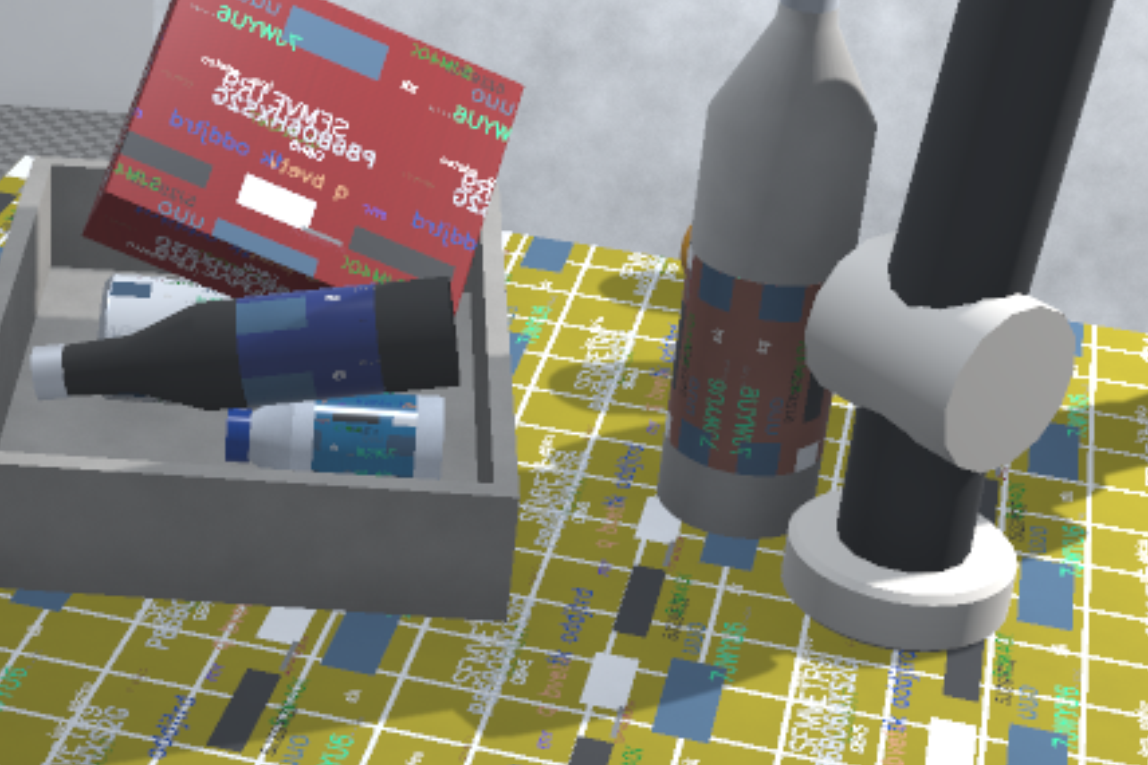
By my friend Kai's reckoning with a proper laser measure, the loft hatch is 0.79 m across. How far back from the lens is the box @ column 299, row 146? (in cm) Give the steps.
Actual size ≈ 20.9 cm
Endpoints: (137, 90), (479, 227)
Apparent size = √((479 - 137)² + (227 - 90)²) = 368 px
Focal length ≈ 2610 px
Depth = focal length · actual size / apparent size = 2610 · 20.9 / 368 = 148.2 cm
